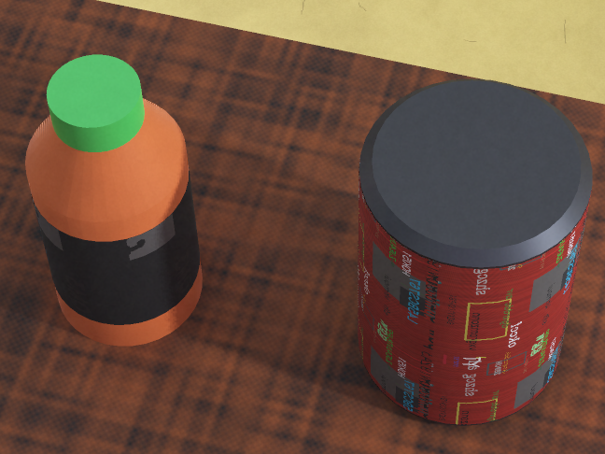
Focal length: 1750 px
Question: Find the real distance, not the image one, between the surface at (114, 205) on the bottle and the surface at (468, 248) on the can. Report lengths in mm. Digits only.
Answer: 120

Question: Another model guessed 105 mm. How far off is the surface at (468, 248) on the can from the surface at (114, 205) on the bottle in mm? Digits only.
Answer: 120

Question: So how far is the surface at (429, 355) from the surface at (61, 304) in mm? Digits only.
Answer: 145

